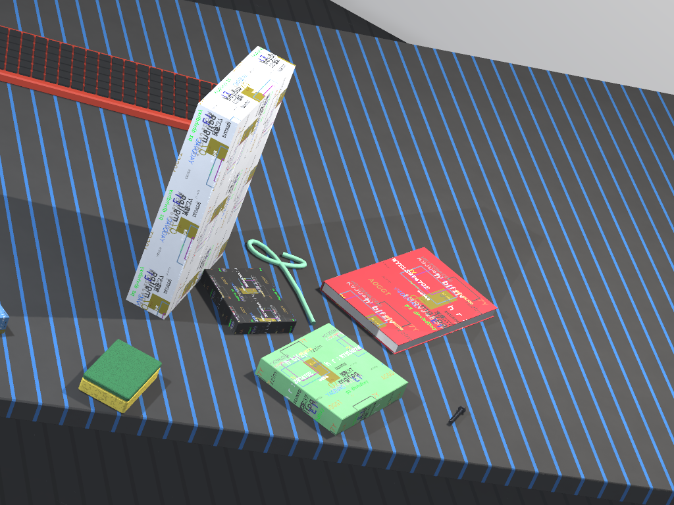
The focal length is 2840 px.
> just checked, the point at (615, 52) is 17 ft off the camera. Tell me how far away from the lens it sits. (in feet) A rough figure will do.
17 ft
